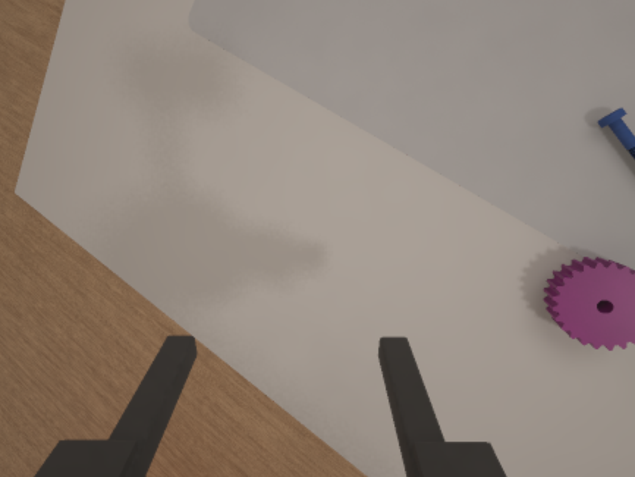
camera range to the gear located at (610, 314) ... 0.18 m
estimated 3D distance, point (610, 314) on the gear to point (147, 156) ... 0.337 m
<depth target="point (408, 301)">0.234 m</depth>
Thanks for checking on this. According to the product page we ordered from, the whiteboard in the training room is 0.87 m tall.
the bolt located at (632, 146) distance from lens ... 0.178 m
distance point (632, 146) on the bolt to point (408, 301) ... 0.145 m
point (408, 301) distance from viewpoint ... 0.234 m
